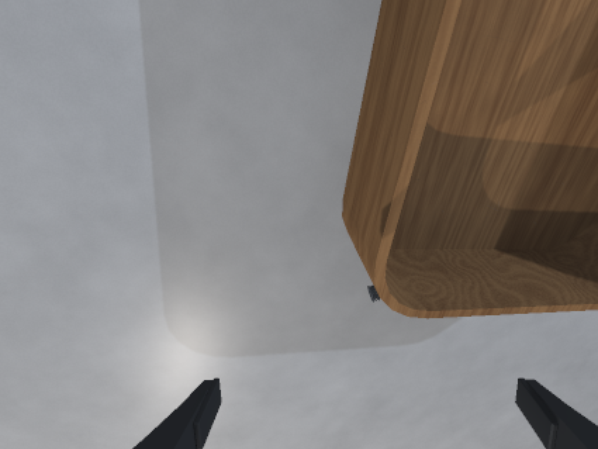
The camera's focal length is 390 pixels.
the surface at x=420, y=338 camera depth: 316mm.
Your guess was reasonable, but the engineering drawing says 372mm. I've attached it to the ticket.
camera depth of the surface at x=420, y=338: 372mm.
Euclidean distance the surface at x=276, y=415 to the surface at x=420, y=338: 167mm.
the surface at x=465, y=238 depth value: 309mm.
